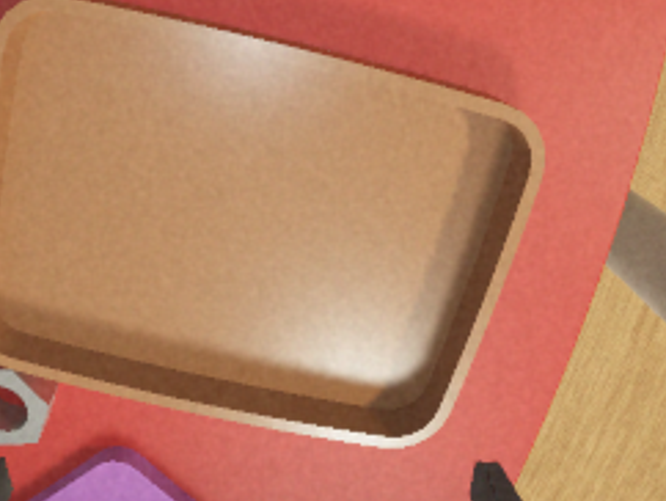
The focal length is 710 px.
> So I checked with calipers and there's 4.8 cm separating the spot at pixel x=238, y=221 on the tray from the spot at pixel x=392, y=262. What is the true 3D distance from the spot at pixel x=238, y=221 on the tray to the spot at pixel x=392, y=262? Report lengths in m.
0.048 meters
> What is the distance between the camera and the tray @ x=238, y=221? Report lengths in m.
0.204 meters
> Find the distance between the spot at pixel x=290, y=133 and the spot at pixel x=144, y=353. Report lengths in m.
0.084 meters
